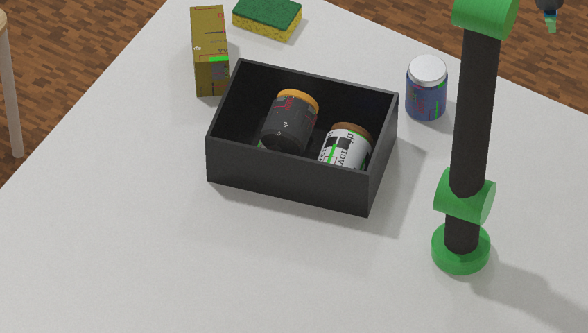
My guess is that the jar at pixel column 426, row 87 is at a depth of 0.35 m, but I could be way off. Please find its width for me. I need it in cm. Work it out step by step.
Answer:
Distance from the camera ≈ 428.9 cm
Edges: (405, 86), (446, 89)
Apparent size = √((446 - 405)² + (89 - 86)²) = 41 px
Focal length ≈ 2370 px
Actual size = distance from the camera · apparent size / focal length = 428.9 · 41 / 2370 = 7.4 cm
